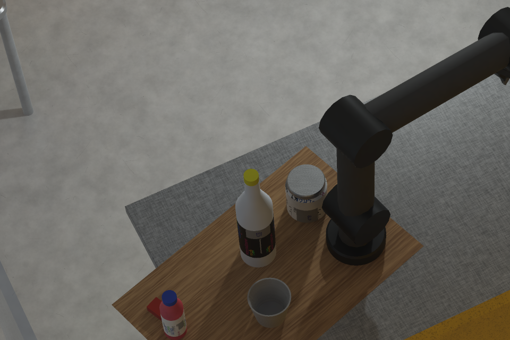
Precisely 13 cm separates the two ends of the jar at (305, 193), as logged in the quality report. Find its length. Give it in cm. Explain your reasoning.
True size = 13.0 cm (as stated)
No estimate is needed, so the answer is 13.0 cm.
